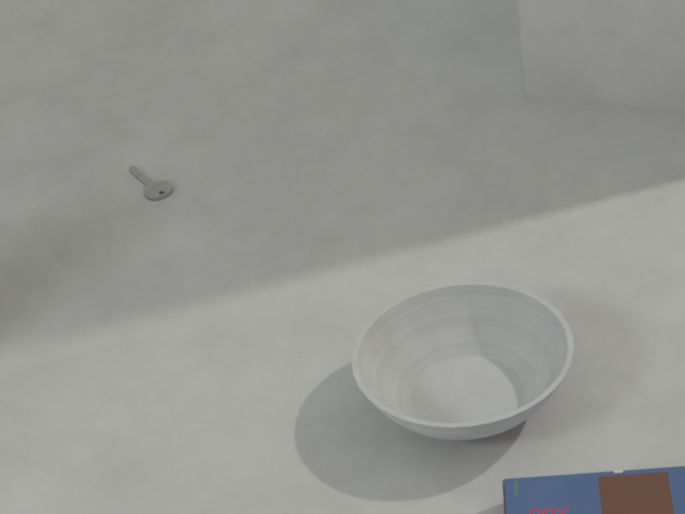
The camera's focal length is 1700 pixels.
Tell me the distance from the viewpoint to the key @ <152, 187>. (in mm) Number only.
1112
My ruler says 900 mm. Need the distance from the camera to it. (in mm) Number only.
900
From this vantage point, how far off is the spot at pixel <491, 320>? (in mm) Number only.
755
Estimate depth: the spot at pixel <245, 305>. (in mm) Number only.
812
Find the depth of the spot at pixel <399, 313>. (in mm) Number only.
753
